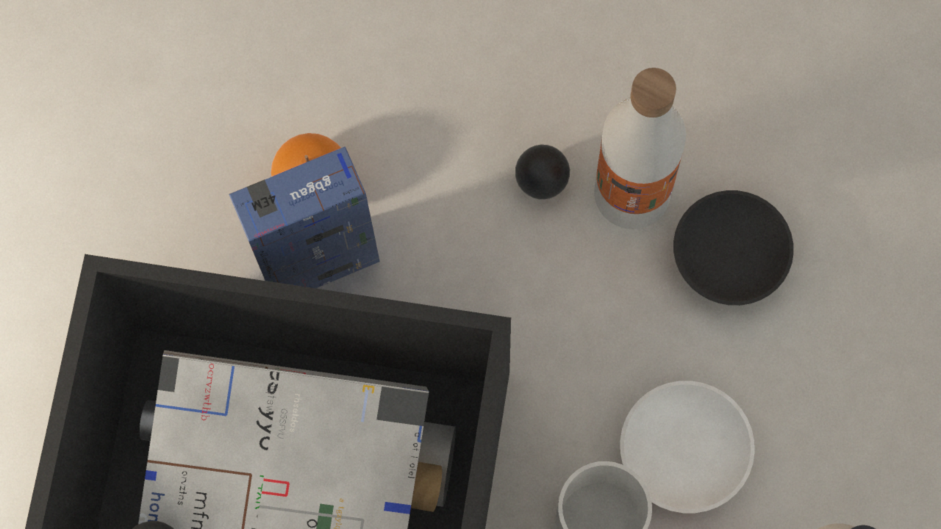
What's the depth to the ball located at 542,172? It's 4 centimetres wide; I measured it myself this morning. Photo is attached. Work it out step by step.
Physical size: about 4.0 cm (your figure)
Opposite edges: (515, 172), (569, 172)
Apparent size = 569 - 515 = 54 px
Focal length: about 2020 px
Depth = focal length * physical size / apparent size = 2020 * 4.0 / 54 = 149.6 cm
